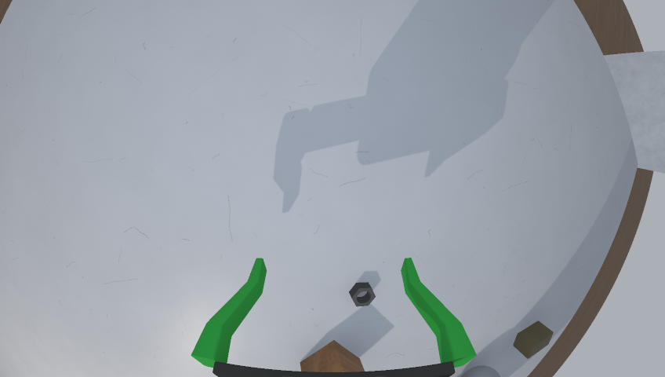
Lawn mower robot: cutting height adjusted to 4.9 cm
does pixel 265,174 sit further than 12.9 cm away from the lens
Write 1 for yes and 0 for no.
1

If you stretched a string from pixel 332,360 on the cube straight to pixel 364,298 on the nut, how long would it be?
5.5 cm

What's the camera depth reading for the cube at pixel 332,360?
17.5 cm

